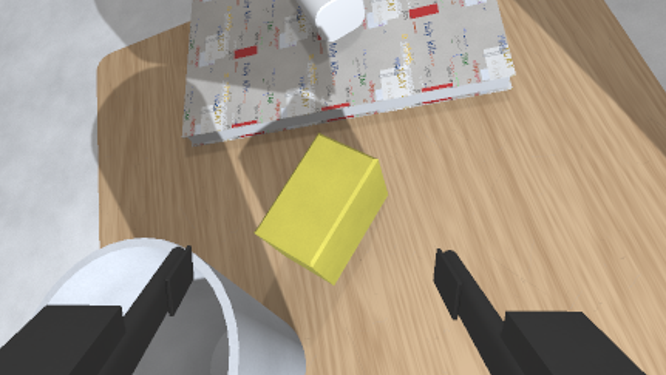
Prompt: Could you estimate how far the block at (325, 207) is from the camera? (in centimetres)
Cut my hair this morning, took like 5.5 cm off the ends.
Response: 20.1

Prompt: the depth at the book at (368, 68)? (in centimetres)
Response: 26.8

